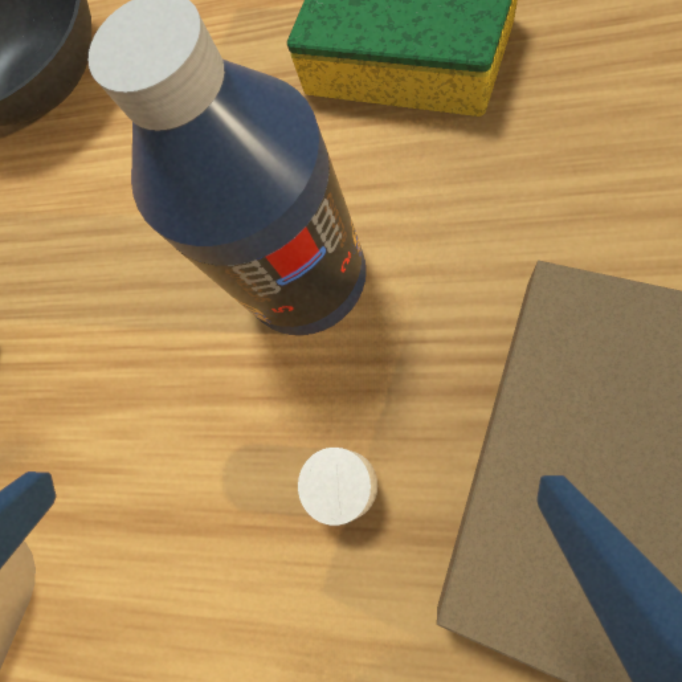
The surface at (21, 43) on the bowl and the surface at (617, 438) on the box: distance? About 44.6 centimetres
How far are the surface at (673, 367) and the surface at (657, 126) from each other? About 13 centimetres
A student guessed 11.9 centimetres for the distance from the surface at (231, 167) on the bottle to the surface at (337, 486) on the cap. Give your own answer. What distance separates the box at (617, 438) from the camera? About 17.2 centimetres
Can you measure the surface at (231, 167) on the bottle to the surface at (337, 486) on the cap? About 12.7 centimetres
